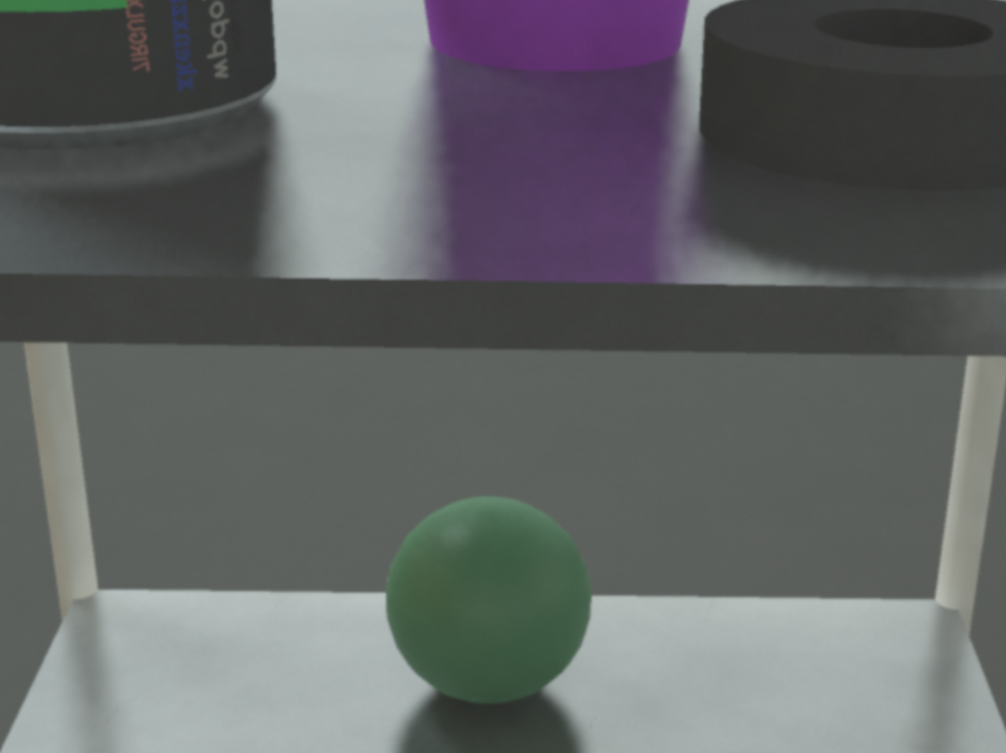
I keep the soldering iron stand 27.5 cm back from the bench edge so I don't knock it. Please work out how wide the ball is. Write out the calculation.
Distance ≈ 47.9 cm
Opposite edges: (386, 600), (591, 600)
Size in the image = 591 - 386 = 205 px
Focal length ≈ 1790 px
Real size = distance × size in the image / focal length = 47.9 × 205 / 1790 = 5.5 cm
